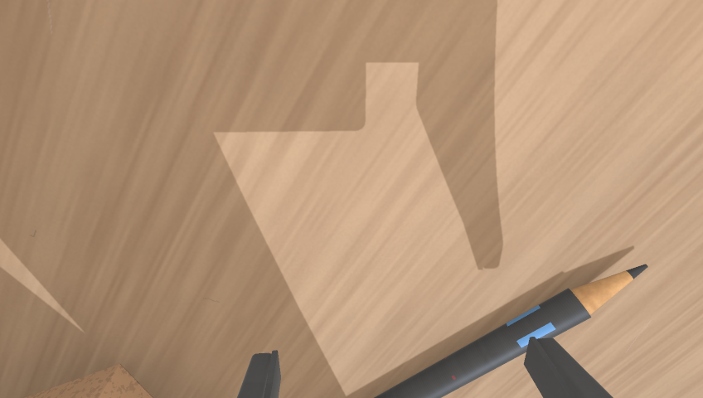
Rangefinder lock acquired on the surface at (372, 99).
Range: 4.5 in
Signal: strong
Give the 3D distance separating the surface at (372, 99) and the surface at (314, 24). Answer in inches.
1 in
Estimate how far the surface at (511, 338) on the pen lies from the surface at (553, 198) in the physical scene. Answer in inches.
I get 2.2 in.
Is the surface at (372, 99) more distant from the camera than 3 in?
Yes
